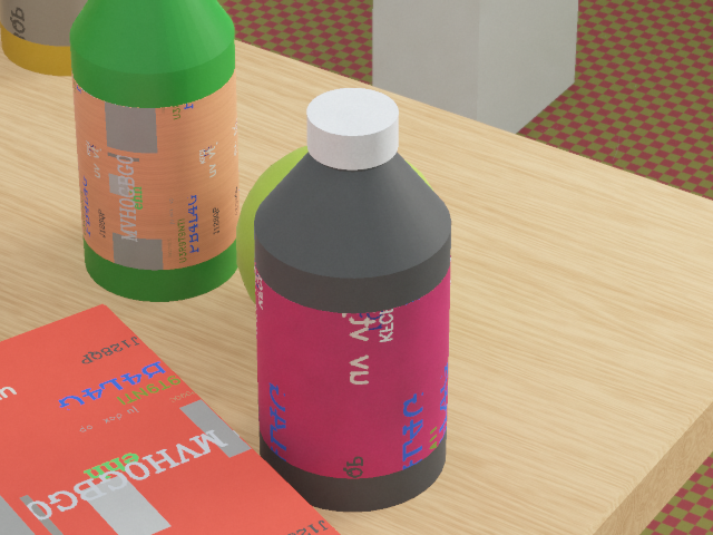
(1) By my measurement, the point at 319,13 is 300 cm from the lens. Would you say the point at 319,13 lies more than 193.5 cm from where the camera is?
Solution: yes
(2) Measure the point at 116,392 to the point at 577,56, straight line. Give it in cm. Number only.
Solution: 200.1
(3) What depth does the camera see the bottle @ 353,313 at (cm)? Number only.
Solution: 90.5
